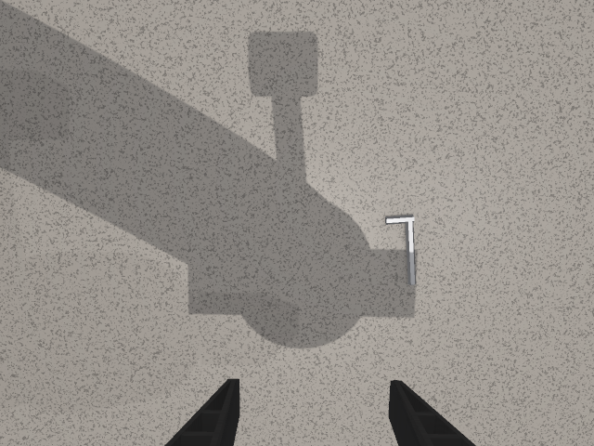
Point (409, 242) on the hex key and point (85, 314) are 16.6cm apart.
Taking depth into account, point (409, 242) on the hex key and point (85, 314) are 16.6cm apart.
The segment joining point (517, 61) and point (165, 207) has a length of 18.2cm.
